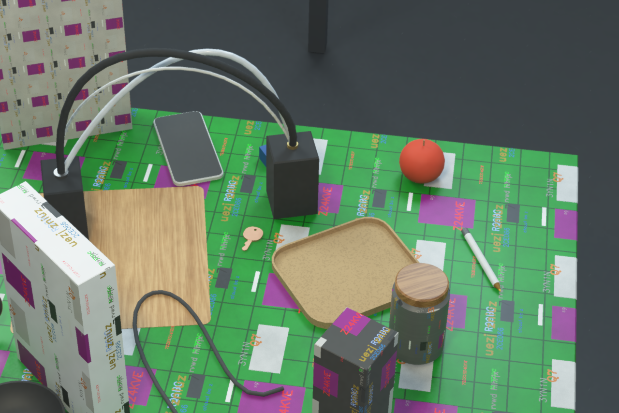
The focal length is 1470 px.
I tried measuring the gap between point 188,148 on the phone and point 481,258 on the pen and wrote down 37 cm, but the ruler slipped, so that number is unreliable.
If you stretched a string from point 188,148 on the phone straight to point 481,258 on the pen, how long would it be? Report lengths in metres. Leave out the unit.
0.48
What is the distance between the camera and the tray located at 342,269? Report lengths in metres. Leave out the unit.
2.05
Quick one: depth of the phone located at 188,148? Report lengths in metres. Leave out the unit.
2.22
